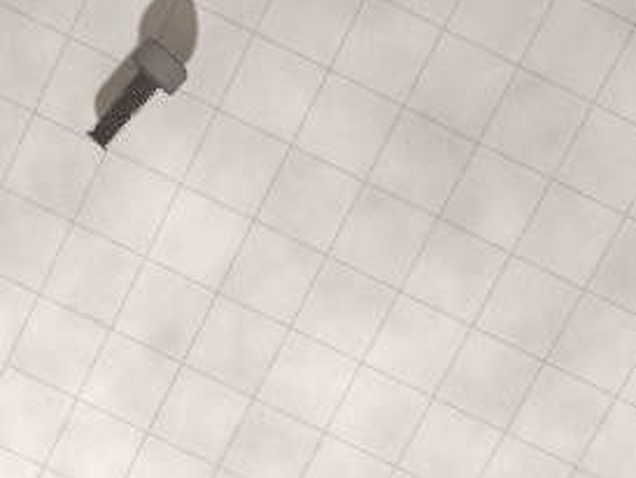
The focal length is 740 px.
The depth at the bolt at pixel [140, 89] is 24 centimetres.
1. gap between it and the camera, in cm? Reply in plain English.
It's 24 centimetres away.
